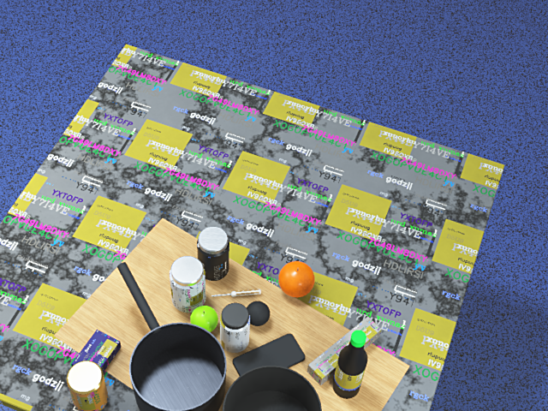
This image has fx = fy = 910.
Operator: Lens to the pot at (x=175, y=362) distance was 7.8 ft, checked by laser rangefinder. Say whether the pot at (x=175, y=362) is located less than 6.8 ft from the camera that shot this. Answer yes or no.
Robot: No.
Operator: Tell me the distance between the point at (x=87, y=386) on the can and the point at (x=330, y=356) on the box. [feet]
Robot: 2 ft.
